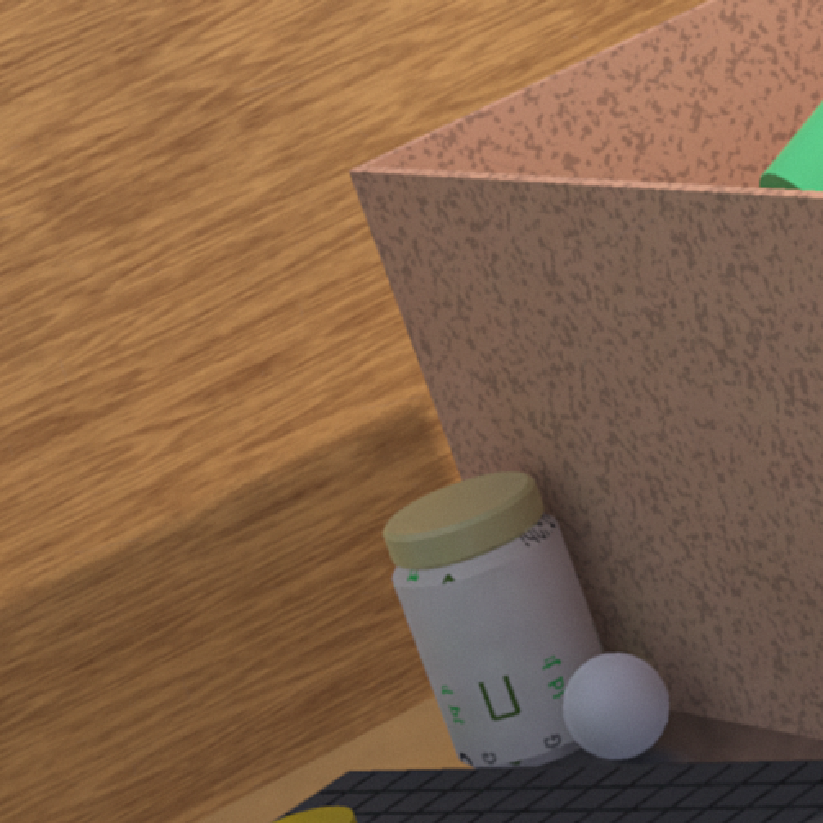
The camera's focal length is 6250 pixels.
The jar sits 2.4 m from the camera.
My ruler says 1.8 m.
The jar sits 1.8 m from the camera.
